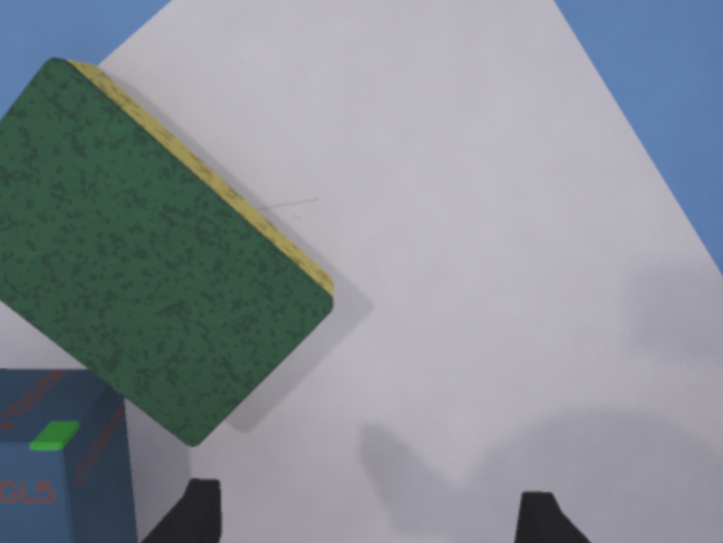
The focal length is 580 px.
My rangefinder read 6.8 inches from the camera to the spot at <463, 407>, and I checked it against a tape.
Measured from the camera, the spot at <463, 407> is 6.8 inches away.
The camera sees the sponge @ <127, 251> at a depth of 5.3 inches.
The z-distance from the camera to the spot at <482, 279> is 6.4 inches.
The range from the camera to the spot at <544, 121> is 5.9 inches.
